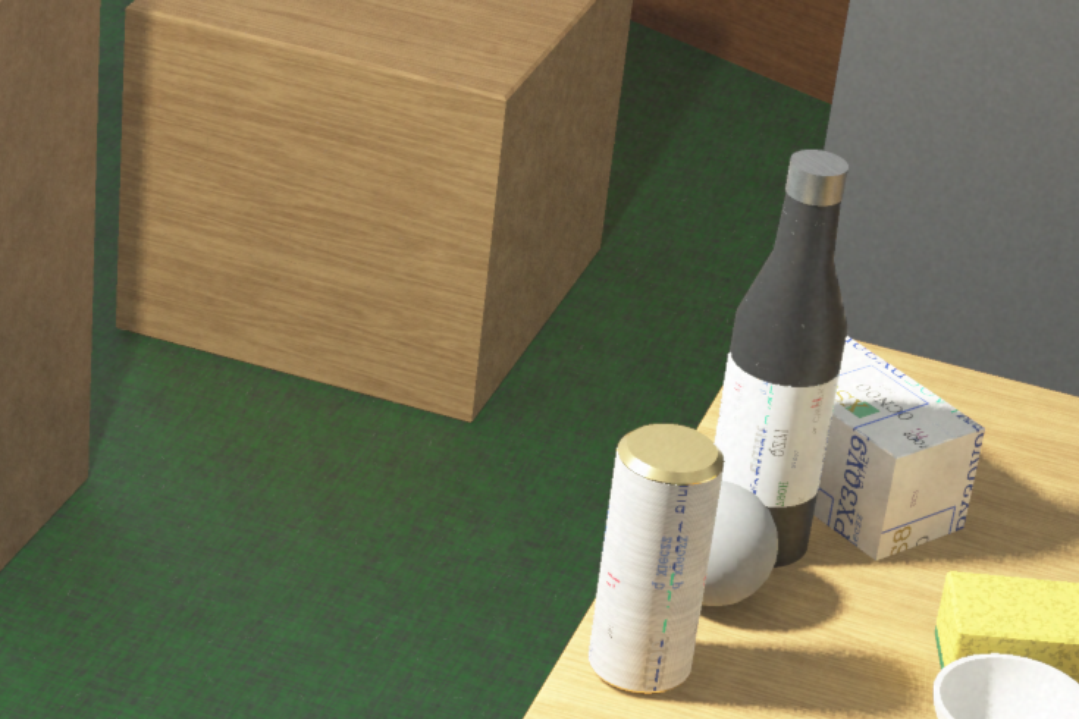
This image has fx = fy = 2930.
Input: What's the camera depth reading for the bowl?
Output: 1.5 meters
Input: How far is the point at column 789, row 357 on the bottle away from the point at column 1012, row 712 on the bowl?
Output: 0.22 meters
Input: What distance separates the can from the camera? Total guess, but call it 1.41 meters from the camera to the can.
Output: 1.44 meters
